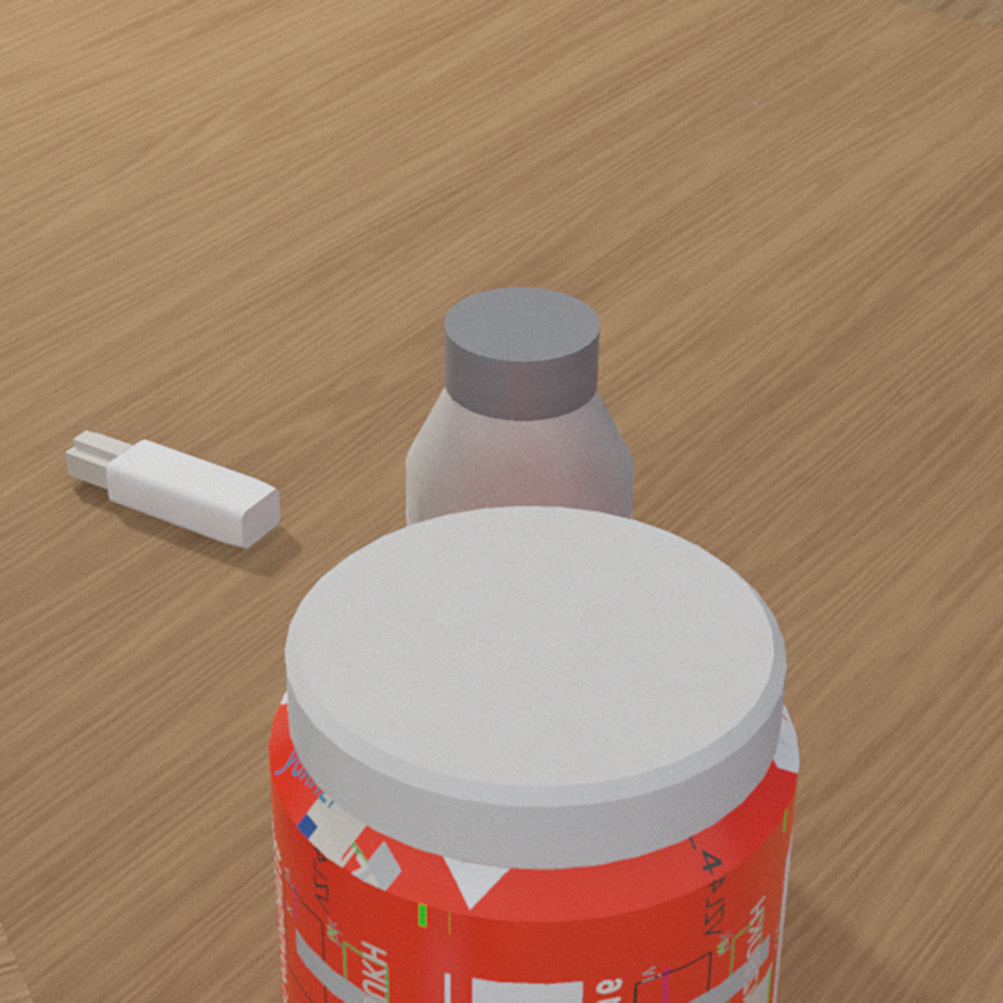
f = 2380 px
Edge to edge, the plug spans 1.7 cm.
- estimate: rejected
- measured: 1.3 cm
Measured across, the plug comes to 1.3 cm.
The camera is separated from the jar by 24.6 cm.
